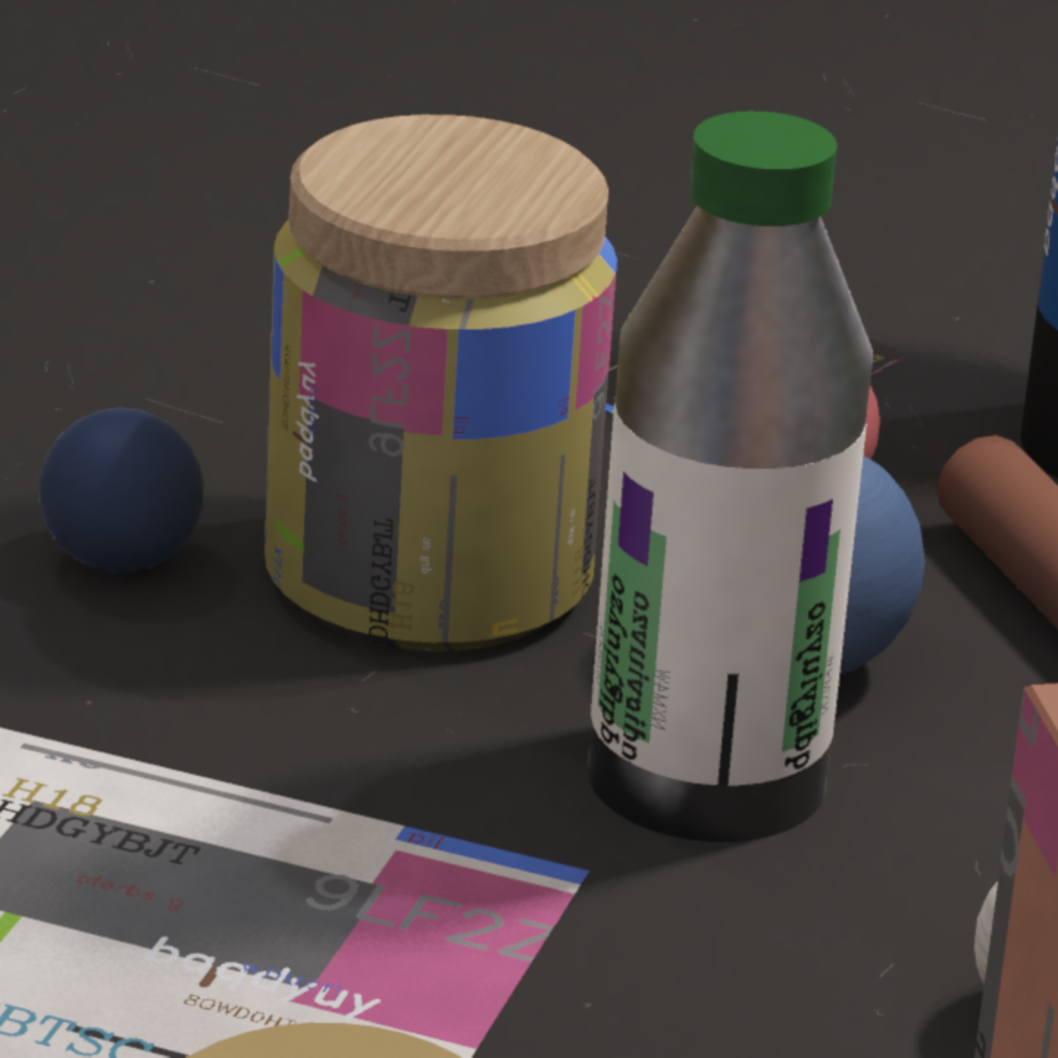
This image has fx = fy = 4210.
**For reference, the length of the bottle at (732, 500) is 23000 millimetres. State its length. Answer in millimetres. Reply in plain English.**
It looks closer to 163 millimetres, so I'd double-check that 23000 millimetres.

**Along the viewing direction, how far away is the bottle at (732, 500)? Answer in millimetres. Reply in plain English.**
Around 892 millimetres.

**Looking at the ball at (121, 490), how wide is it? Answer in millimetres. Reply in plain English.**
It measures about 39 millimetres.

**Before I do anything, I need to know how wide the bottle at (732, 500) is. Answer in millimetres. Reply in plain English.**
That'd be about 54 millimetres.

